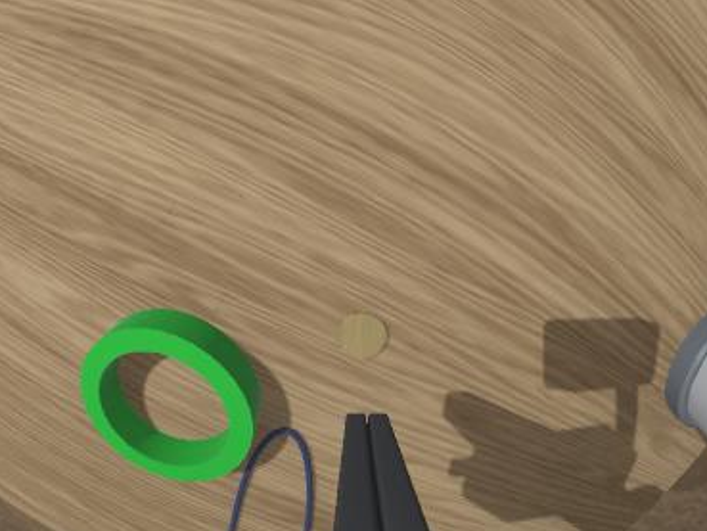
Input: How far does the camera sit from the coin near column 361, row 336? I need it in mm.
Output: 197 mm
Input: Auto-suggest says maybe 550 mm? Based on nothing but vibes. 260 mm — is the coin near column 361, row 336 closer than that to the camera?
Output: yes
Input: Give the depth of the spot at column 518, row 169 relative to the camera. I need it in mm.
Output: 177 mm
